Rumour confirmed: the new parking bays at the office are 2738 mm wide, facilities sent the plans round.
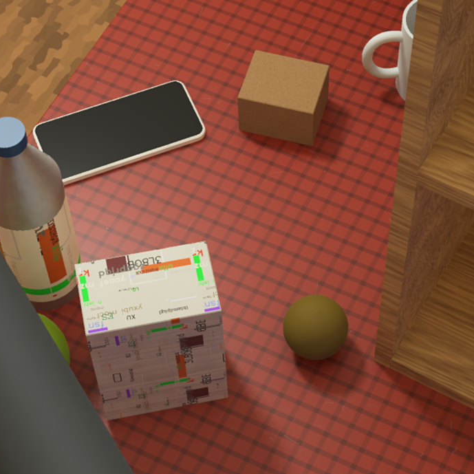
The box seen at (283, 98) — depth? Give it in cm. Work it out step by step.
Physical size ≈ 8.2 cm
Opposite edges: (241, 88), (325, 106)
Apparent size = √((325 - 241)² + (106 - 88)²) = 86 px
Focal length ≈ 1380 px
Depth = focal length · physical size / apparent size = 1380 · 8.2 / 86 = 131.6 cm
